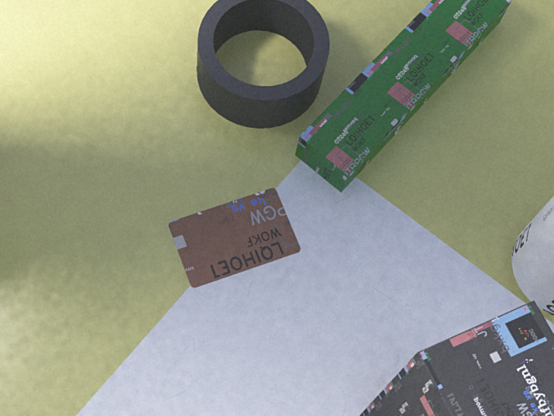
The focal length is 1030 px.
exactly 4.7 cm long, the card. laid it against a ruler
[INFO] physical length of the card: 4.7 cm.
